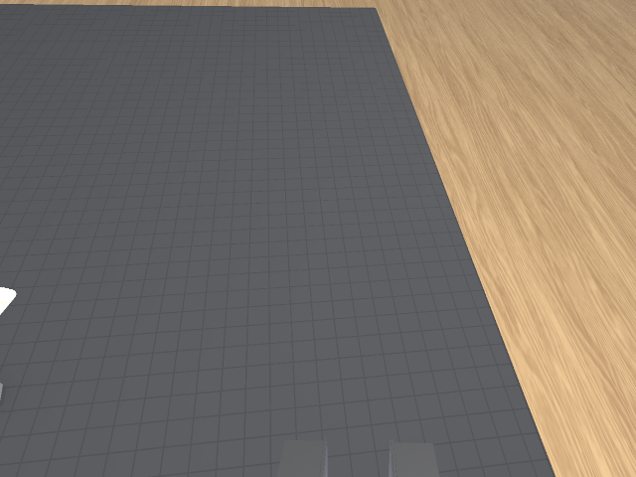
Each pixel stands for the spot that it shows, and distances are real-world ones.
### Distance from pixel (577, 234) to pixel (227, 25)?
52 in

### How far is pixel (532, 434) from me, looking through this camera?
7 in

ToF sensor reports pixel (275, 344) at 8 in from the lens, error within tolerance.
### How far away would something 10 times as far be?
80 in

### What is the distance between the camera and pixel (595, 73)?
79 in

